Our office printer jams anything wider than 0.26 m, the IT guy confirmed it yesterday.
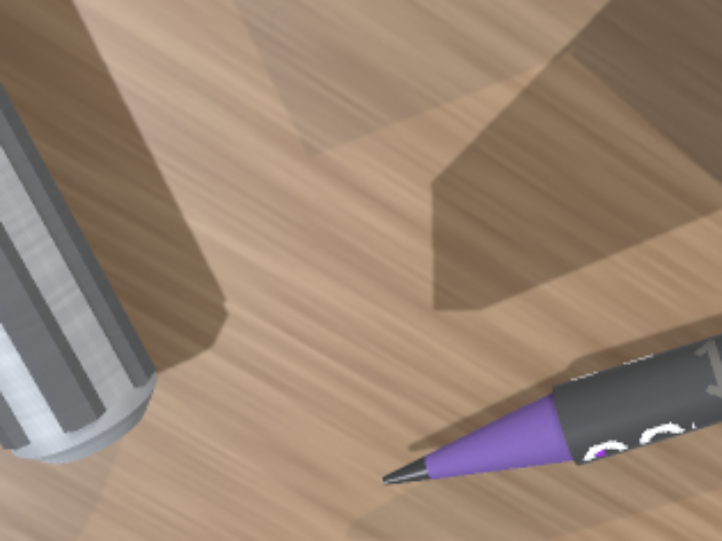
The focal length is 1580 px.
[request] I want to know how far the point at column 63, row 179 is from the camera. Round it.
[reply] Roughly 0.2 m.
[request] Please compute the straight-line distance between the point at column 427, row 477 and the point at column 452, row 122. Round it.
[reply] Roughly 0.05 m.
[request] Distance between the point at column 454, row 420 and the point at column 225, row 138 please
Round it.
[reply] Roughly 0.05 m.
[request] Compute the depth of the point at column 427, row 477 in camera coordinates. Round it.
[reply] Roughly 0.21 m.
